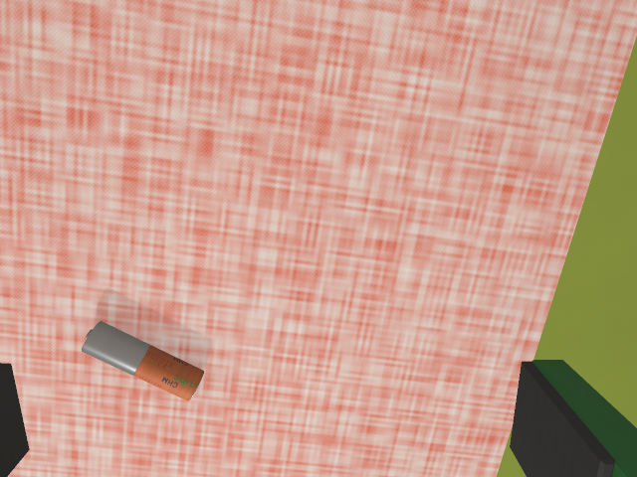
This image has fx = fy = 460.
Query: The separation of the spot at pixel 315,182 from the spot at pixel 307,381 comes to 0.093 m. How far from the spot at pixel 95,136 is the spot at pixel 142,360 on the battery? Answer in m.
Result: 0.093 m.
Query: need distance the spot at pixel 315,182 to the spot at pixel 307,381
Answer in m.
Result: 0.093 m.
